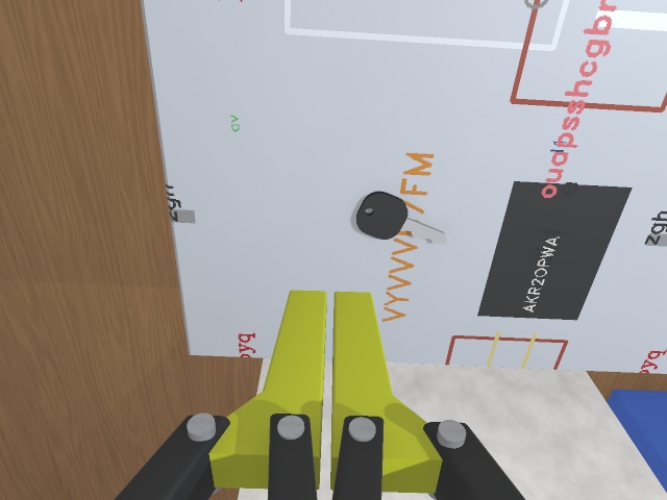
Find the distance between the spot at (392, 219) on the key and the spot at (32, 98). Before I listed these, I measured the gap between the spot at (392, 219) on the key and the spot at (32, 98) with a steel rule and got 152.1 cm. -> The answer is 152.1 cm.
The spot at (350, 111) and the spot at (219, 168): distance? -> I get 9.2 cm.
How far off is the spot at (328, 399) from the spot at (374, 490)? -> I get 92.8 cm.
